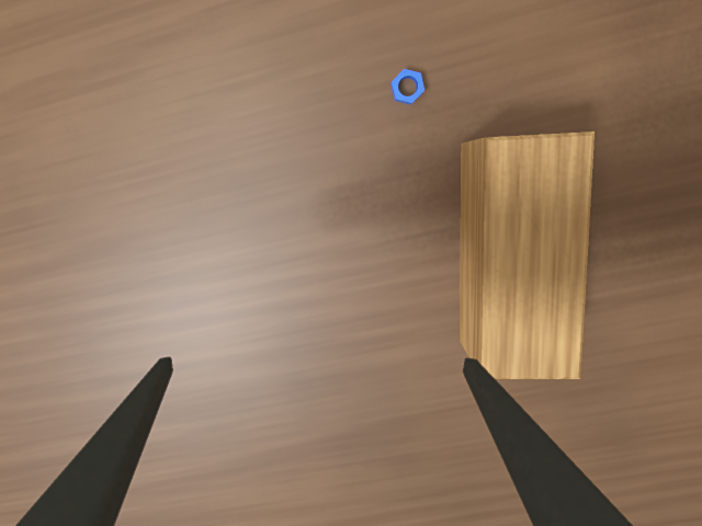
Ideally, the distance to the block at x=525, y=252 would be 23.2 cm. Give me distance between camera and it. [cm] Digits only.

18.8

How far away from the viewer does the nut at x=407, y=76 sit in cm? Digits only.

21.7

